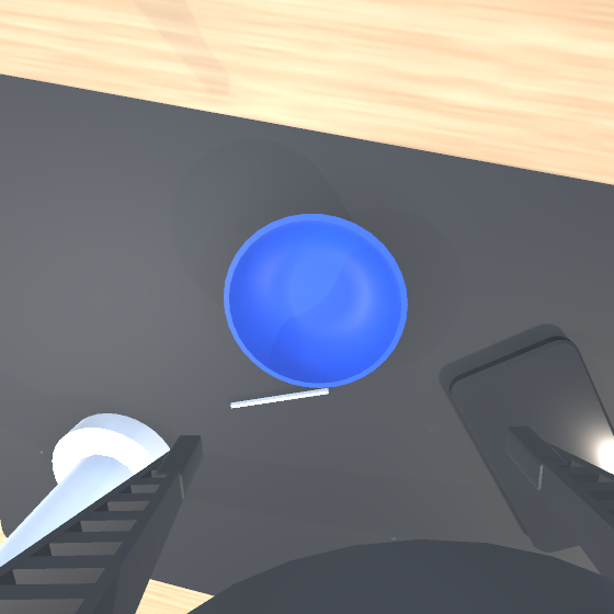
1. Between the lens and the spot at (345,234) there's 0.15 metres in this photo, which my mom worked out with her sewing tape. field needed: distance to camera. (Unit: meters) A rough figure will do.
0.15 metres
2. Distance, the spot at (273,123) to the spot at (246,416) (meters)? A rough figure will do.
0.14 metres
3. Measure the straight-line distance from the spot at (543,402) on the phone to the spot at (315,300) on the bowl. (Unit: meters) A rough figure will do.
0.11 metres
